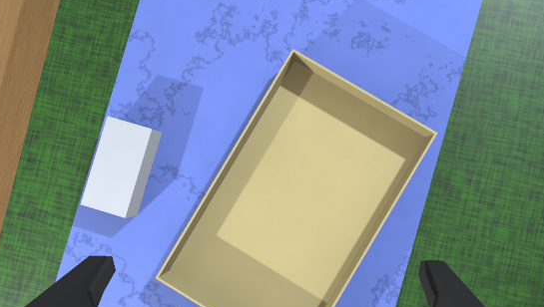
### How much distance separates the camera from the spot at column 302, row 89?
0.426 metres

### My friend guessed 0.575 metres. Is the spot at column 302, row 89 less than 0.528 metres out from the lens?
yep

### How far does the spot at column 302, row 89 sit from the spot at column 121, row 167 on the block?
0.193 metres

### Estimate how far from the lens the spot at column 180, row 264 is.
0.425 metres

